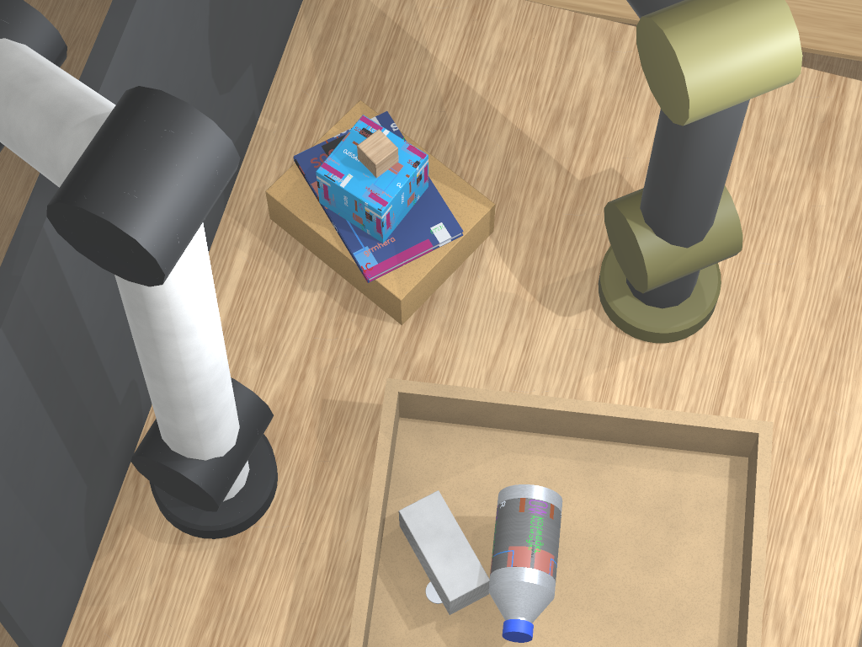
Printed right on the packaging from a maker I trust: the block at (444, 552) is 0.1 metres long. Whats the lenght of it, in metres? 0.1
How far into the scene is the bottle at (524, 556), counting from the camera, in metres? 1.64
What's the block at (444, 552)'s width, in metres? 0.05
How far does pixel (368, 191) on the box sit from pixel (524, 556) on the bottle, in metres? 0.36
